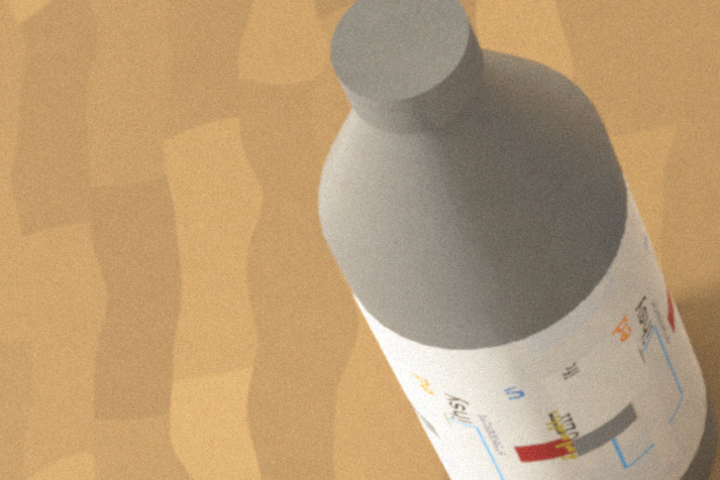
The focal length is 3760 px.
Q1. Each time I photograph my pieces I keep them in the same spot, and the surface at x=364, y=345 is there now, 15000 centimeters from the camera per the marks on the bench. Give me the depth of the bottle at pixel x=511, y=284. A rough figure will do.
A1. 81 centimeters

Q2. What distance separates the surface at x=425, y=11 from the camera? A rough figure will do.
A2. 79 centimeters

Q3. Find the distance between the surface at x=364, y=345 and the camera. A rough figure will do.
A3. Roughly 97 centimeters. The 15000 centimeters figure must have the wrong number or unit.

